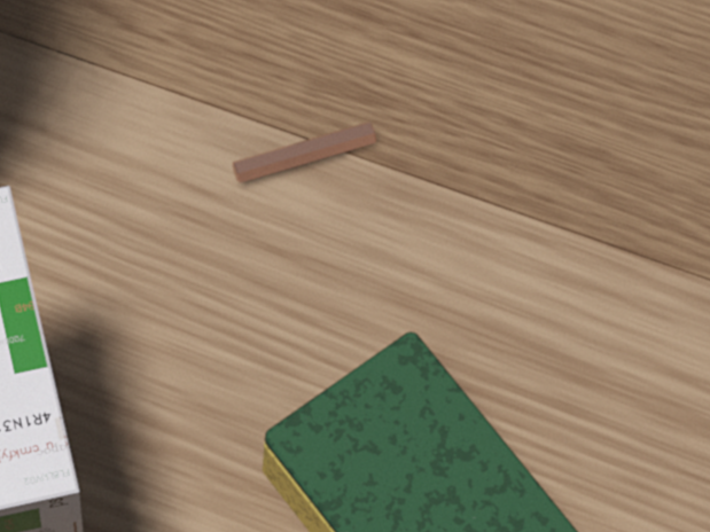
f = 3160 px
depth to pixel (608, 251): 44in.
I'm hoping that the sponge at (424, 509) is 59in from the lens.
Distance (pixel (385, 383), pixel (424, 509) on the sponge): 2in.
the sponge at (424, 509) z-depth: 41in.
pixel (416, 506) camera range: 41in.
